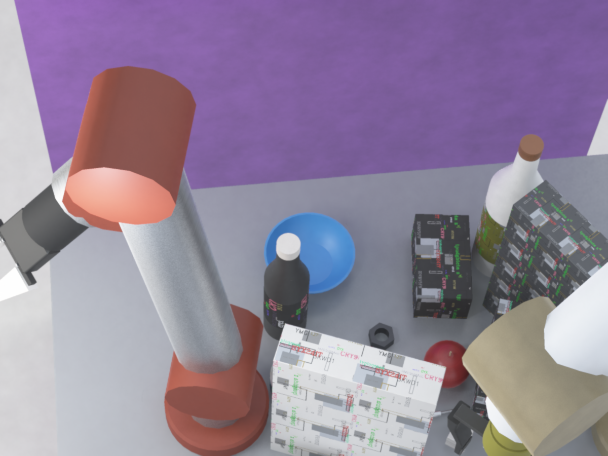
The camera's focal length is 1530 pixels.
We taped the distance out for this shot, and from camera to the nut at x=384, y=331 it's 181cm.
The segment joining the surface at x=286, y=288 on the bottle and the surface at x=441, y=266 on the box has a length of 21cm.
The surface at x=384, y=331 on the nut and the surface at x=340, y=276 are 9cm apart.
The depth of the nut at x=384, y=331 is 181cm.
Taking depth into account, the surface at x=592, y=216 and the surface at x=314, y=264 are 35cm apart.
